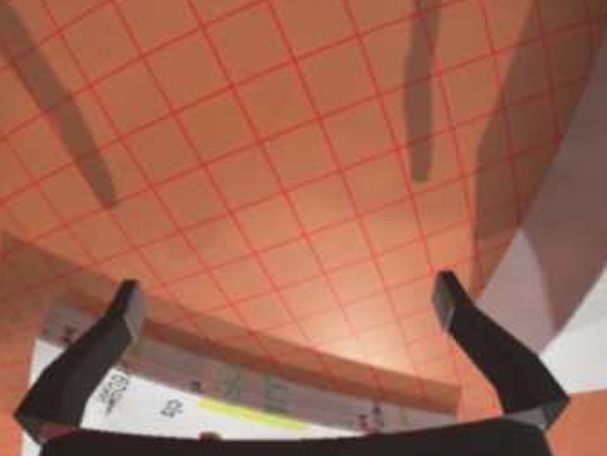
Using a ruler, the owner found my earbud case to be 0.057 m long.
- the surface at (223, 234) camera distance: 0.153 m
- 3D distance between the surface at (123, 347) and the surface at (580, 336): 0.155 m
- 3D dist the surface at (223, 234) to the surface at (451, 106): 0.087 m
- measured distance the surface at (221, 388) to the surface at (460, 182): 0.129 m
